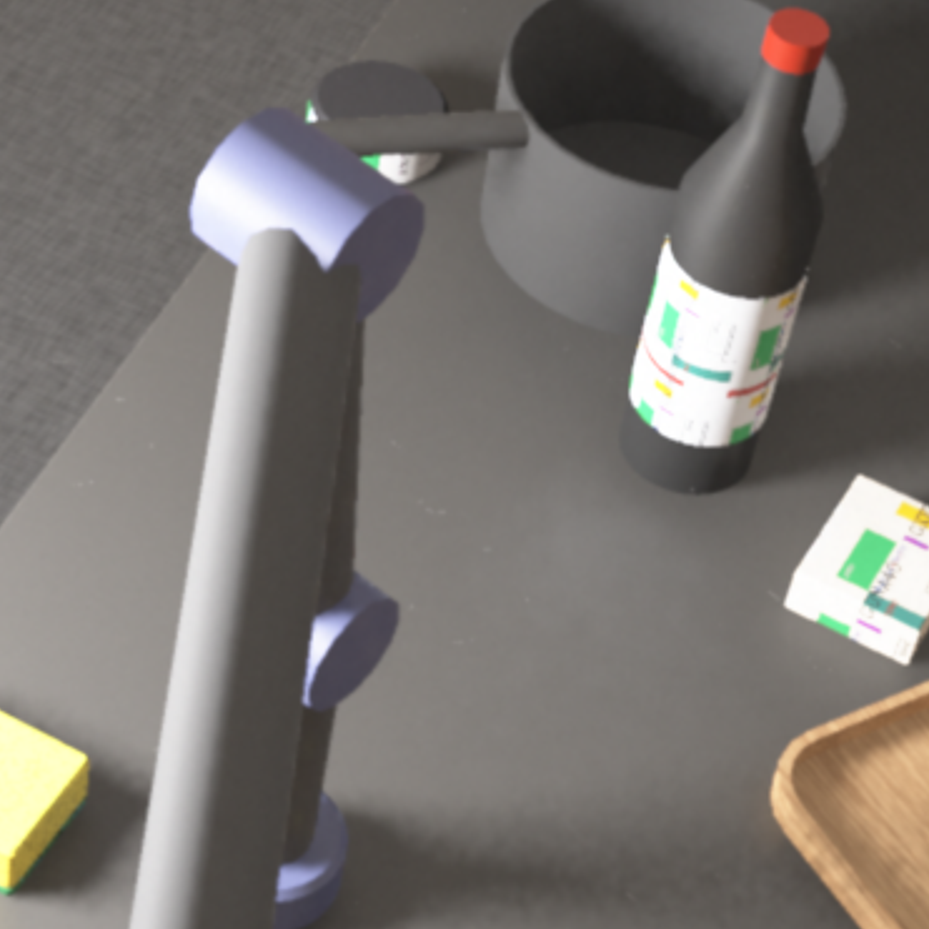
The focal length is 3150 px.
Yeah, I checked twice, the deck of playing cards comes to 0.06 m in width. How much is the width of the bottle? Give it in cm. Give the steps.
Distance ≈ 165.0 cm
Opposite edges: (668, 233), (807, 268)
Size in the image = √((807 - 668)² + (268 - 233)²) = 143 px
Real size = distance × size in the image / focal length = 165.0 × 143 / 3150 = 7.5 cm
